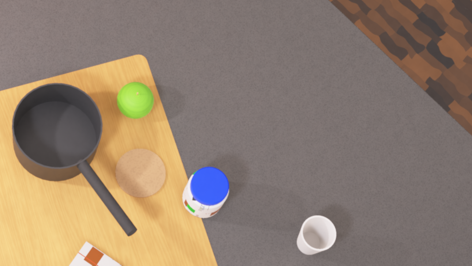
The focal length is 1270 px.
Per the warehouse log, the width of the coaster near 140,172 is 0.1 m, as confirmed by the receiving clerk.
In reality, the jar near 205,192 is 0.08 m wide.
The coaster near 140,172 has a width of 0.1 m.
